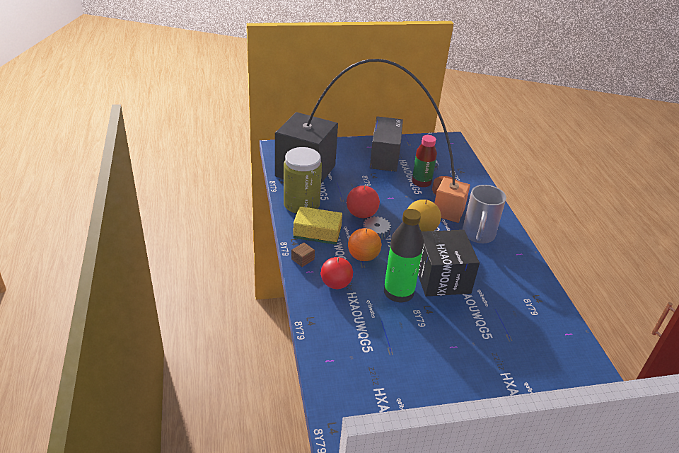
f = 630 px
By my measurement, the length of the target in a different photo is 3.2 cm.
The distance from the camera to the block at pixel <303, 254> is 119.5 cm.
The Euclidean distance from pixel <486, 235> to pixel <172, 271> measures 135.3 cm.
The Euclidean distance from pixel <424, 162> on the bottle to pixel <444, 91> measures 227.3 cm.
